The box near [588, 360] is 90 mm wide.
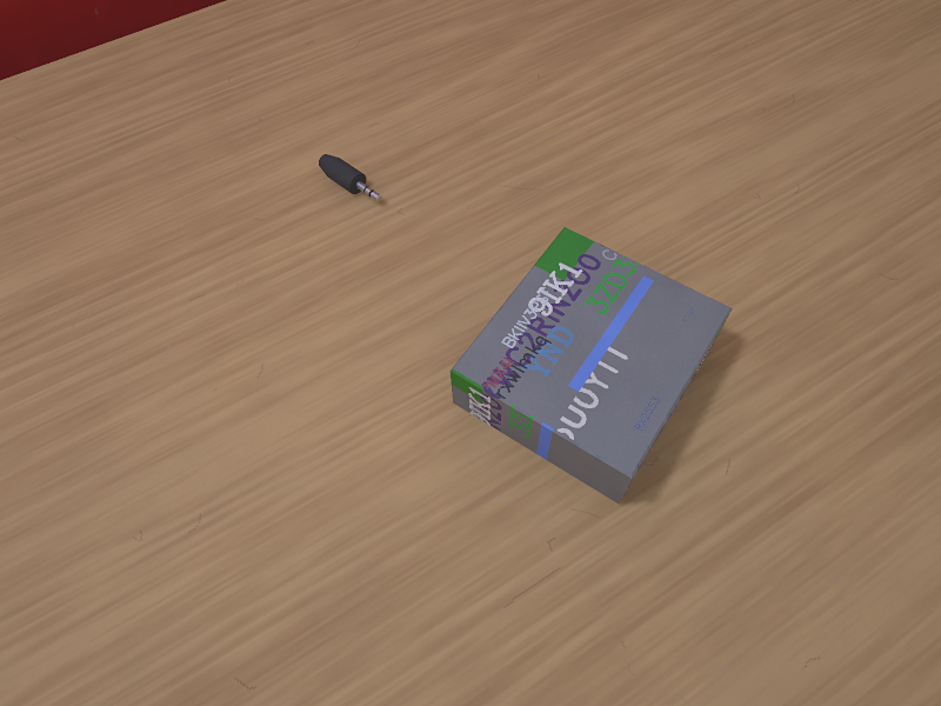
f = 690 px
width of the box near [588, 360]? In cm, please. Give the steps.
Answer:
Physical span ≈ 9.0 cm (your figure)
So the width is 9.0 cm.
